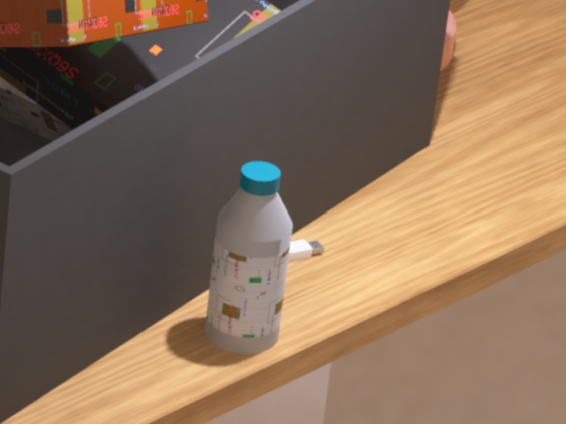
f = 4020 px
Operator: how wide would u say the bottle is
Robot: Roughly 0.06 metres.
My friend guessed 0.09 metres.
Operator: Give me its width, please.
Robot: About 0.06 metres.
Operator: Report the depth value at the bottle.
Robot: Close to 3.07 metres.
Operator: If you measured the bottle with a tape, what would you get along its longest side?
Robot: Looks like 0.15 metres.
